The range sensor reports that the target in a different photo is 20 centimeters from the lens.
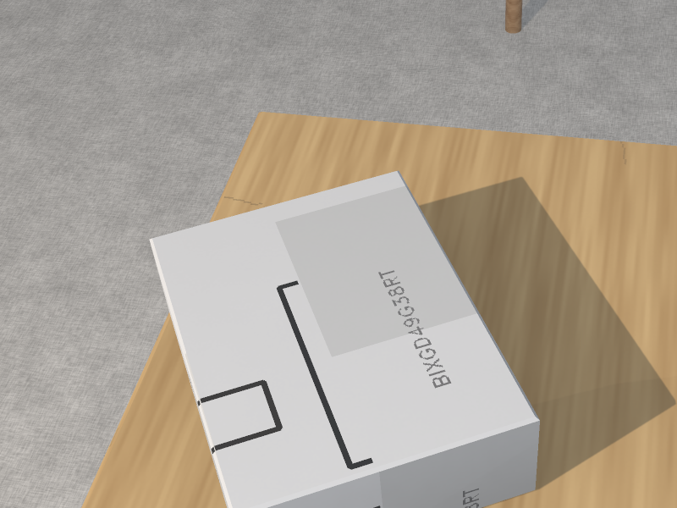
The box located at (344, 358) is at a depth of 26.7 centimeters.
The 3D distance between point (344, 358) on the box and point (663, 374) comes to 8.5 centimeters.
